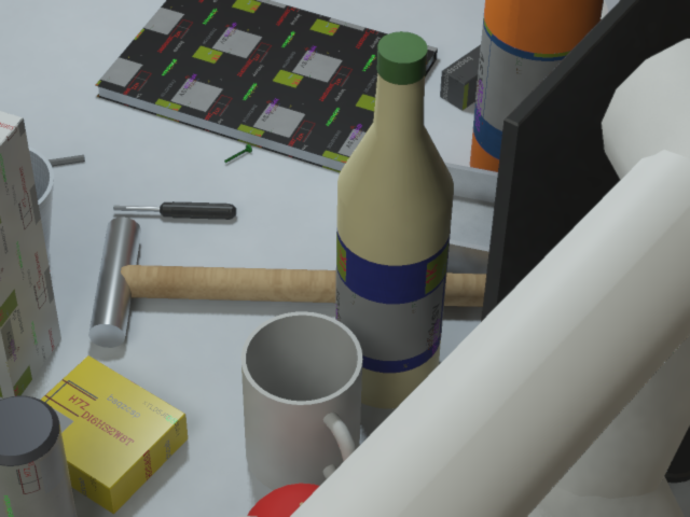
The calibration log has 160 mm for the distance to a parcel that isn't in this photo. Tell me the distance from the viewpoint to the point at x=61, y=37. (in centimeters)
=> Approximately 145.7 centimetres.
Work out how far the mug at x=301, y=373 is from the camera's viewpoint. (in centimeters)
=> Approximately 114.3 centimetres.
